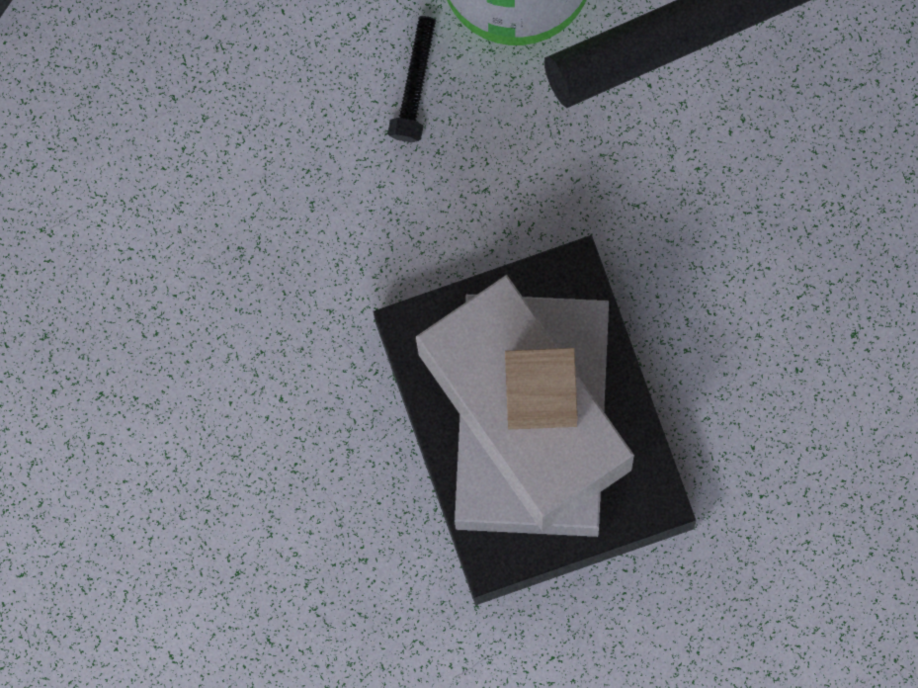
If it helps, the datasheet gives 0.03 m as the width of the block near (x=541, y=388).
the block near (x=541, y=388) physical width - 0.03 m.
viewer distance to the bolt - 1.98 m.
